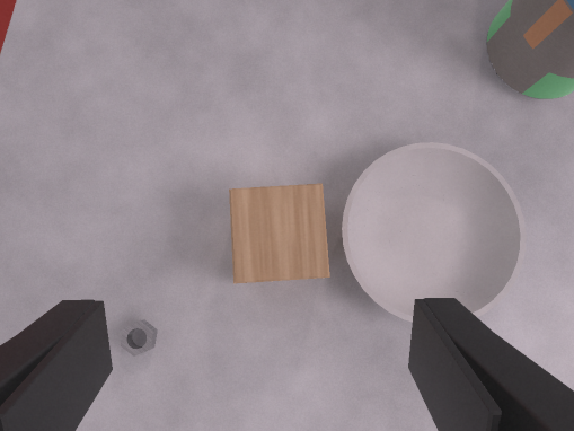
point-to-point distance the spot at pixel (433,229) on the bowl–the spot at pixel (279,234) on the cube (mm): 97
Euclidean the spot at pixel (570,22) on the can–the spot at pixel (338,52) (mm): 117
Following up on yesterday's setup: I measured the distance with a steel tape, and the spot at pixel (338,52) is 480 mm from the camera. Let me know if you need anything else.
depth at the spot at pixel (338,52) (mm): 480
